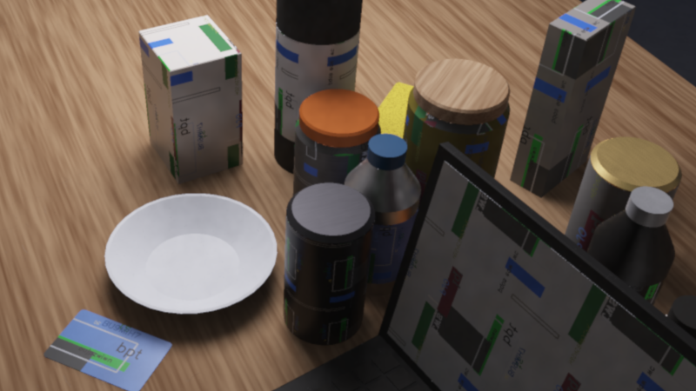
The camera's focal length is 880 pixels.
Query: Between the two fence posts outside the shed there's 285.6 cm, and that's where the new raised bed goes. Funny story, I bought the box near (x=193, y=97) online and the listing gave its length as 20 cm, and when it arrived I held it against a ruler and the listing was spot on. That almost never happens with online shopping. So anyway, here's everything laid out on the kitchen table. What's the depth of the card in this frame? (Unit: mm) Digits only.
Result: 943
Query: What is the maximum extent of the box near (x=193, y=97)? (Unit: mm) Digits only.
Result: 200
